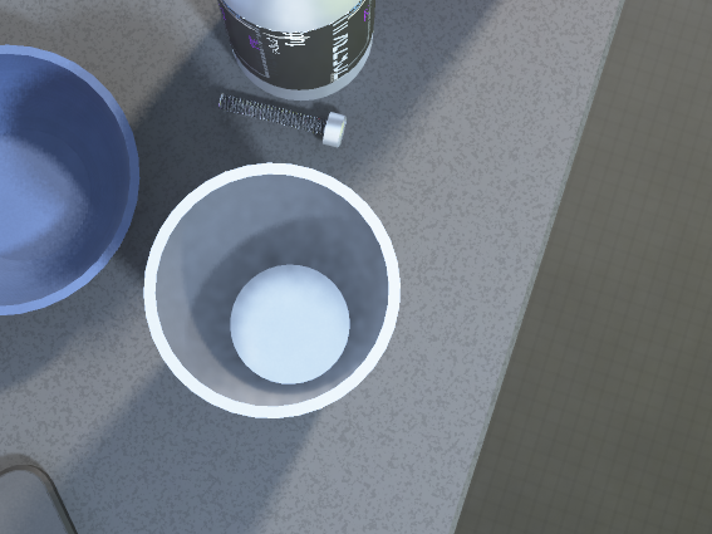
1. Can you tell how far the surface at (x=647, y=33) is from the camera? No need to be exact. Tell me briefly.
The camera is separated from the surface at (x=647, y=33) by 122 centimetres.
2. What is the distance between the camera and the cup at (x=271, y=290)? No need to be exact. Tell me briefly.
Along the camera's viewing axis, the cup at (x=271, y=290) is 46 centimetres out.
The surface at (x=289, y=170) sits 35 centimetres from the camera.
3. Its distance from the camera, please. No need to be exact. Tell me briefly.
Relative to the camera, the surface at (x=289, y=170) sits at a depth of 35 centimetres.
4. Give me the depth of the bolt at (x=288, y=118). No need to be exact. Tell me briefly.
The bolt at (x=288, y=118) sits 46 centimetres from the camera.
